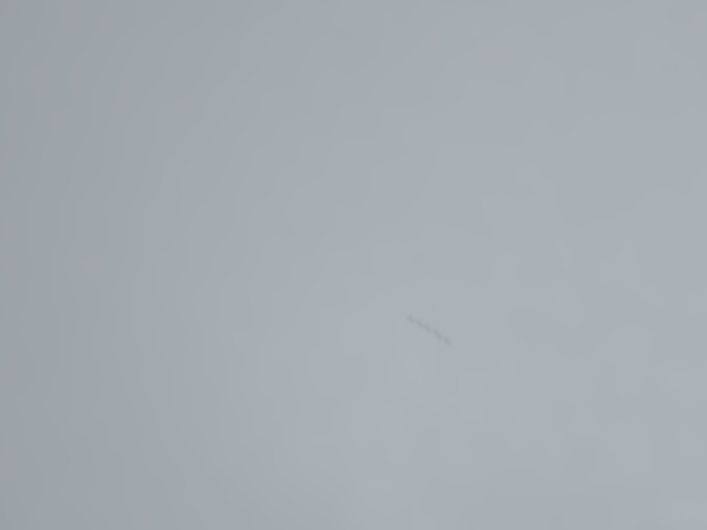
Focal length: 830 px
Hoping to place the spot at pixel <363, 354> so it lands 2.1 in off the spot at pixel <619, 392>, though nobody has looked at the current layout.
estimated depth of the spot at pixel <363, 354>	4.9 in.
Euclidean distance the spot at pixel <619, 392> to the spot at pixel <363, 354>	1.5 in.
